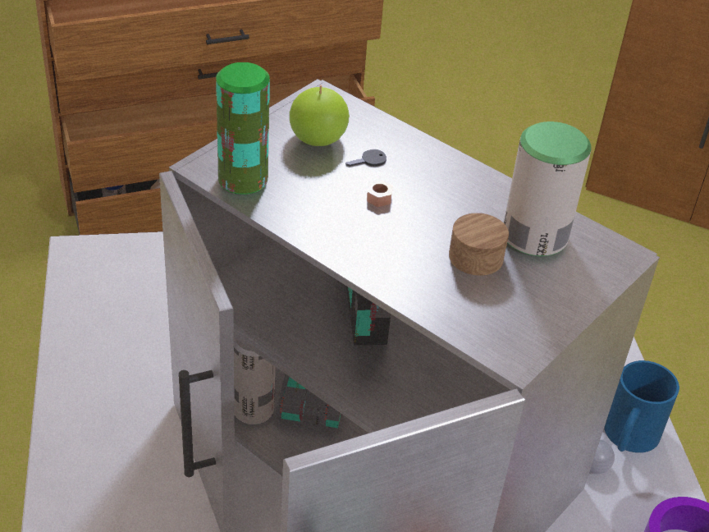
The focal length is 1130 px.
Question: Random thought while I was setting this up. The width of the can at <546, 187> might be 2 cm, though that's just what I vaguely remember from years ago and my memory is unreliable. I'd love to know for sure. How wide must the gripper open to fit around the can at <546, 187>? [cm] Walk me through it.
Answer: Distance ≈ 108.1 cm
Opposite edges: (511, 182), (579, 195)
Apparent span = sqrt((579 - 511)^2 + (195 - 182)^2) = 69 px
True span = distance * apparent span / focal length = 108.1 * 69 / 1130 = 6.6 cm
